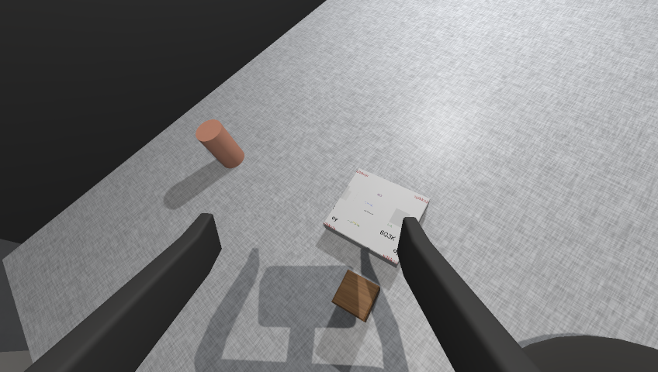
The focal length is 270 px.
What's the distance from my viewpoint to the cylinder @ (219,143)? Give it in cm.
36.9cm

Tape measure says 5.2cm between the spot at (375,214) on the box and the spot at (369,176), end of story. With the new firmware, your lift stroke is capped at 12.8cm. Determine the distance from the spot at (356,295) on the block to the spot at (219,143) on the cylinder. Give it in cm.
26.2cm

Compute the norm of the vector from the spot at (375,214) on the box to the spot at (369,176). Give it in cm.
5.2cm

